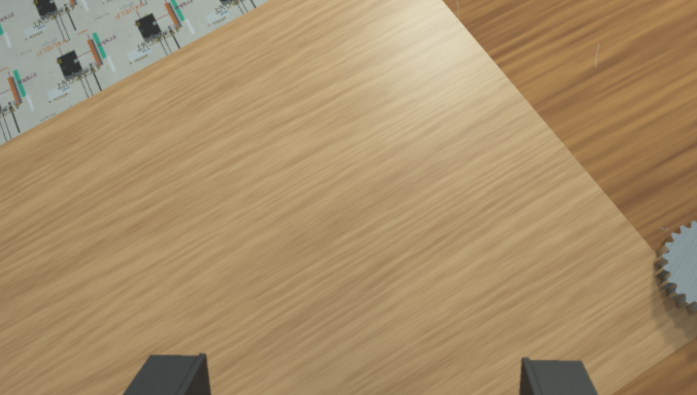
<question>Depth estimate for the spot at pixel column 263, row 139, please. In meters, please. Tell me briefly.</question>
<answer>Roughly 0.314 m from the viewpoint.</answer>
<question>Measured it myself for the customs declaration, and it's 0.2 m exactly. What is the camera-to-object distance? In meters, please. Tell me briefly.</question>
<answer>The camera is 0.2 m from the spot at pixel column 263, row 139.</answer>
